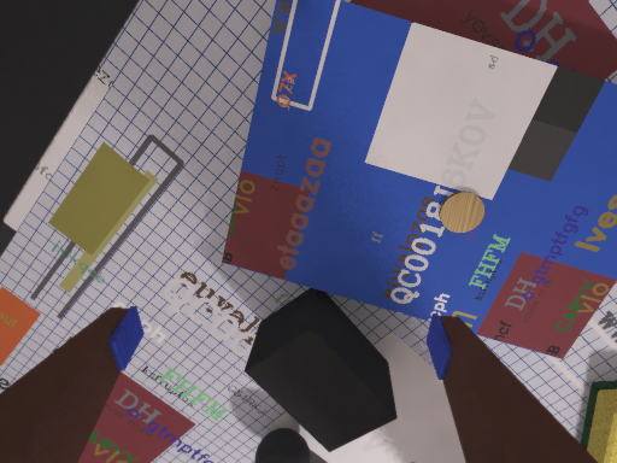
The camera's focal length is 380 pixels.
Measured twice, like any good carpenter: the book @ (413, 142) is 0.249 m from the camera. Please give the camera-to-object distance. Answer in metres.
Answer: 0.249 m
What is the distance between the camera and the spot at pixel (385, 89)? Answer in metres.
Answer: 0.238 m
